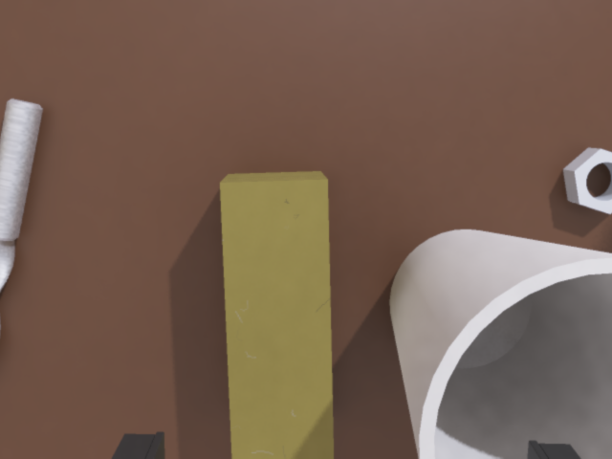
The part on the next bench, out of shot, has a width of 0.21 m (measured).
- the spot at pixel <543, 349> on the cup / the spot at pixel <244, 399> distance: 0.1 m
